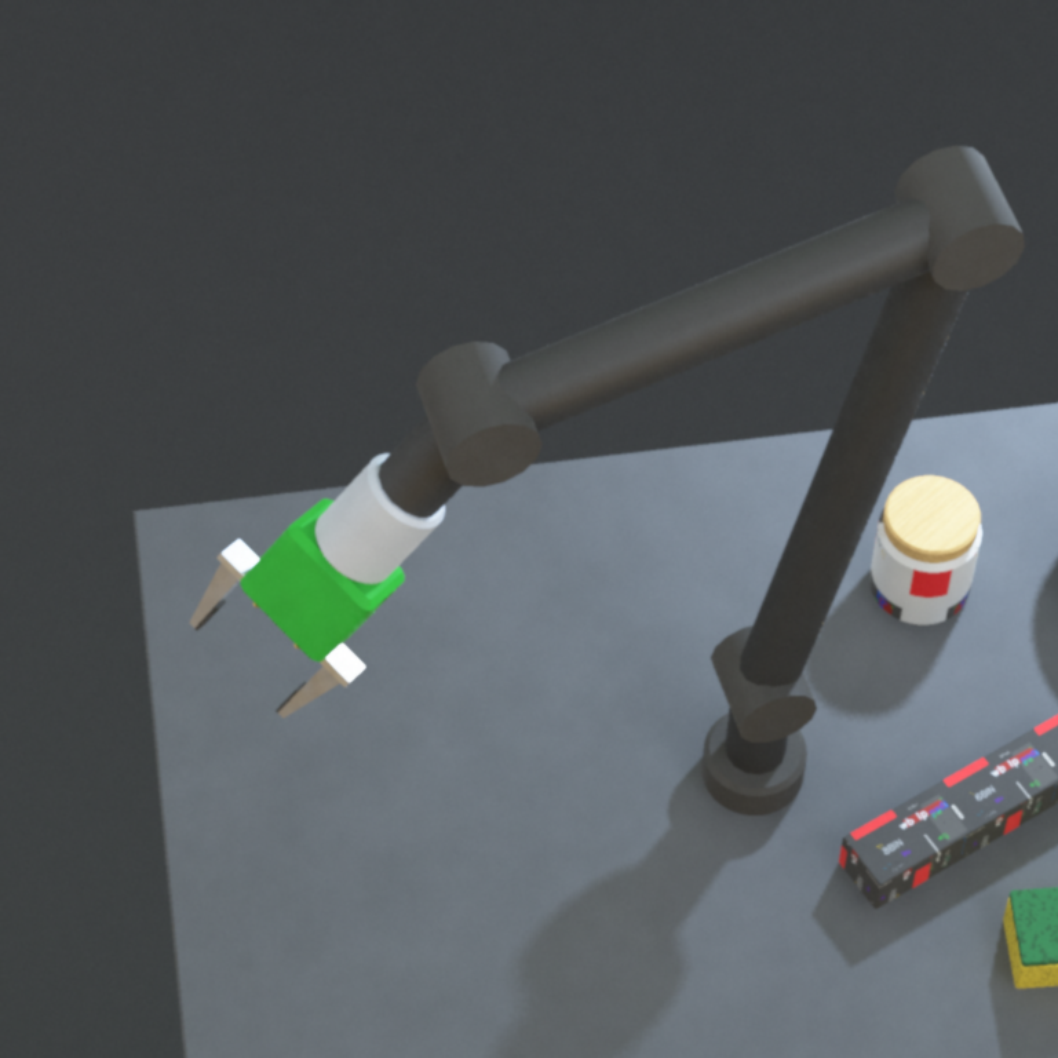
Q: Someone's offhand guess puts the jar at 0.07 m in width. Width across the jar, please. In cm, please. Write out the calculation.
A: Distance ≈ 222.3 cm
Endpoints: (875, 541), (975, 558)
Size in pixels = √((975 − 875)² + (558 − 541)²) = 101 px
Focal length ≈ 3110 px
Actual size = distance × size in pixels ÷ focal length = 222.3 × 101 ÷ 3110 = 7.2 cm
